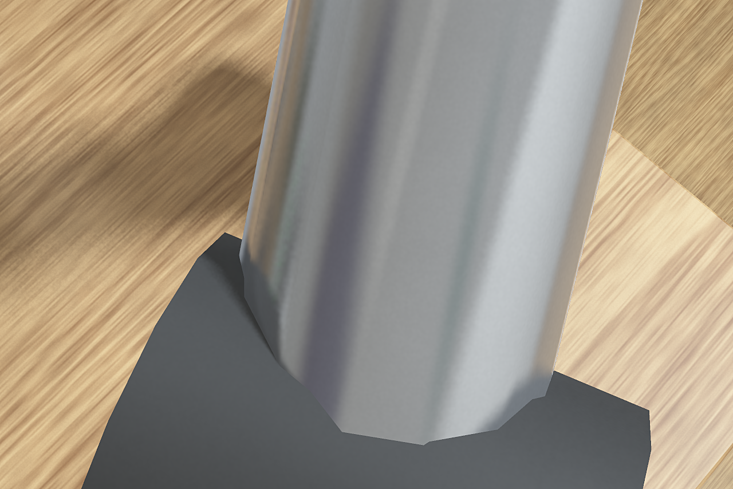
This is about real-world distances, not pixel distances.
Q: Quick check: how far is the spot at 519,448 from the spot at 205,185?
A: ~21.4 inches
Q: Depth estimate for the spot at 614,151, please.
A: ~31 inches
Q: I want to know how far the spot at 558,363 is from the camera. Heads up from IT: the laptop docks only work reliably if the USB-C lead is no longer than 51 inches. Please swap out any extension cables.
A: ~29.2 inches
